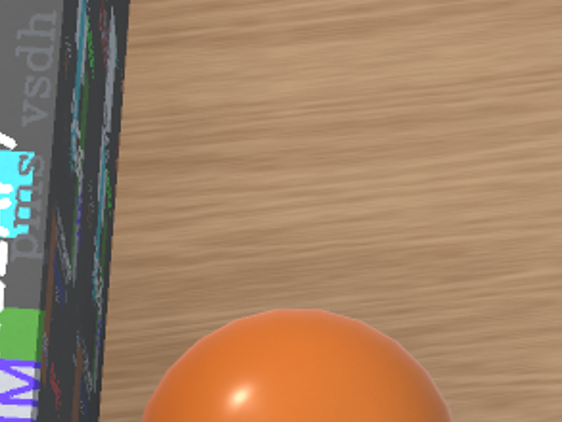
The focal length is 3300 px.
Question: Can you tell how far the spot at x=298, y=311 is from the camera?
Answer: The camera sees the spot at x=298, y=311 at a depth of 24.6 inches.

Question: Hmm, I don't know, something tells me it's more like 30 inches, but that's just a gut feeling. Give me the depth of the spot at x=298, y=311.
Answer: In camera coordinates, the spot at x=298, y=311 has a depth of 24.6 inches.

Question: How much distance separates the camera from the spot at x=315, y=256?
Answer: Along the camera's viewing axis, the spot at x=315, y=256 is 26.4 inches out.

